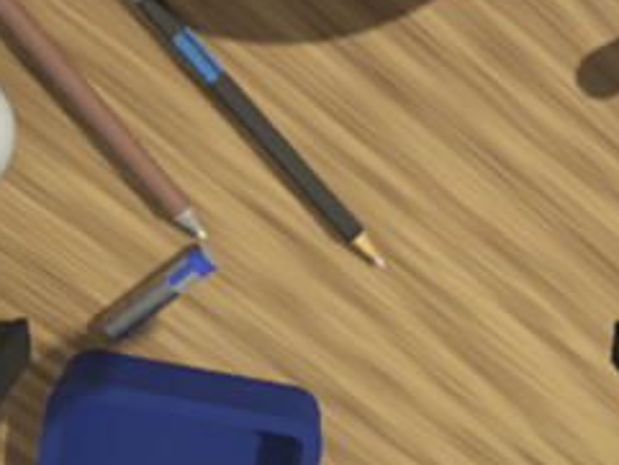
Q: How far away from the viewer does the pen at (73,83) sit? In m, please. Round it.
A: 0.26 m
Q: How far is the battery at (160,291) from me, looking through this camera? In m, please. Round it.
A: 0.28 m
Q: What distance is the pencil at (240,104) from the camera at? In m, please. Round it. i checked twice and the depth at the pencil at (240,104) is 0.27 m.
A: 0.27 m
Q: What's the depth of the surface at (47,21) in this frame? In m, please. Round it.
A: 0.27 m
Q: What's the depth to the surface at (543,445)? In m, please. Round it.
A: 0.32 m
